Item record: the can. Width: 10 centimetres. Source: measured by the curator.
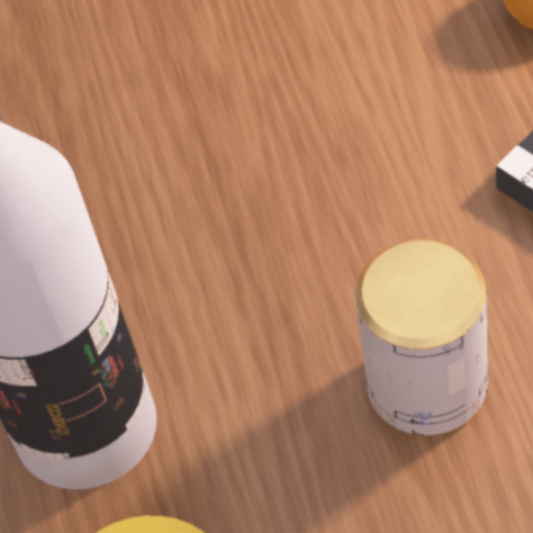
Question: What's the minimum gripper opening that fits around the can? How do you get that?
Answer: Real size ≈ 10.0 cm, as given
Answer: 10.0 cm
